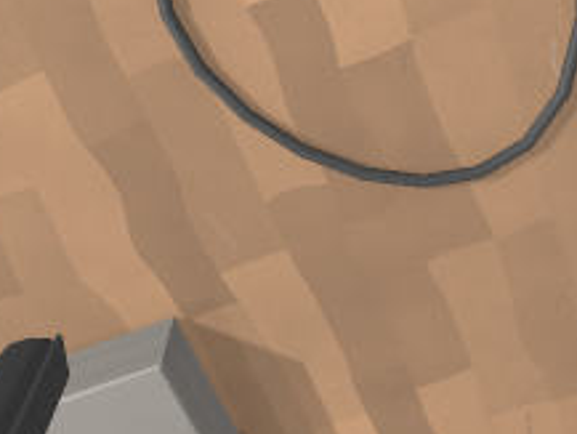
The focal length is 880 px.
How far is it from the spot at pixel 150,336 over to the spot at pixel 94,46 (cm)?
7.6
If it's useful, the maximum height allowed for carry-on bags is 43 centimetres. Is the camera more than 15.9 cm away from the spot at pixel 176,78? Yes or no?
yes
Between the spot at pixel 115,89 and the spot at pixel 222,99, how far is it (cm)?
2.6
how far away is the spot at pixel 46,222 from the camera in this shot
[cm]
23.4
